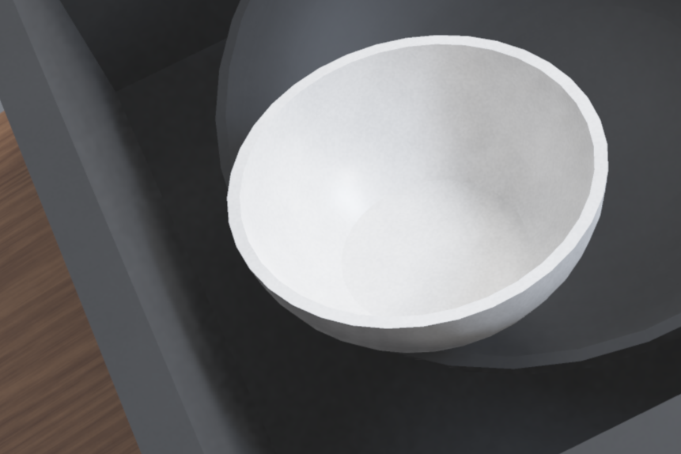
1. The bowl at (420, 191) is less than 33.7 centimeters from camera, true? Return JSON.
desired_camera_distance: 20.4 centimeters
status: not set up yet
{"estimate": false}
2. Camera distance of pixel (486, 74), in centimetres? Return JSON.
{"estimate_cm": 40.7}
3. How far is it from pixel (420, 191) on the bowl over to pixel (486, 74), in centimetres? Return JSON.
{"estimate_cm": 3.5}
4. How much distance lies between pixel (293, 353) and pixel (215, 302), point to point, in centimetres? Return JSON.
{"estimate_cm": 3.2}
